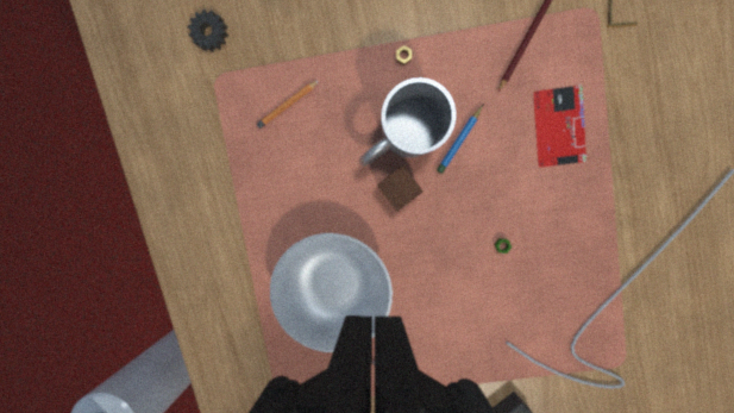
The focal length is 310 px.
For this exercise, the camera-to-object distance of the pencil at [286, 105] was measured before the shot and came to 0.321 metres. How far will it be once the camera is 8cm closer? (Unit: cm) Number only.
24.1
